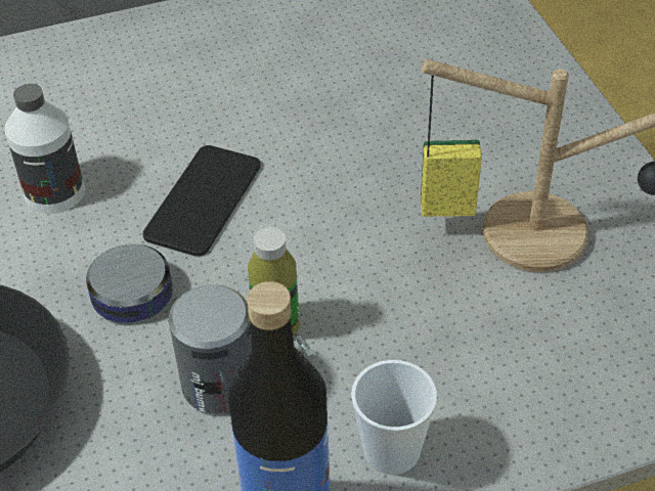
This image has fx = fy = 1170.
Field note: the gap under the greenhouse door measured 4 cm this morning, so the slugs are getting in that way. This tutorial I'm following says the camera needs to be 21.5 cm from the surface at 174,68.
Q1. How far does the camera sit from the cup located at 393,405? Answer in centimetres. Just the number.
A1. 107.2

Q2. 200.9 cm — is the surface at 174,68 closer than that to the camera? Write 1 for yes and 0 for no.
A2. 1

